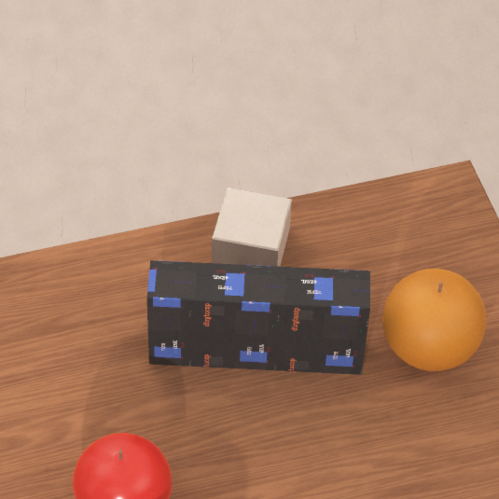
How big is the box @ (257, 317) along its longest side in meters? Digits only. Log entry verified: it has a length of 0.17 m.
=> 0.17
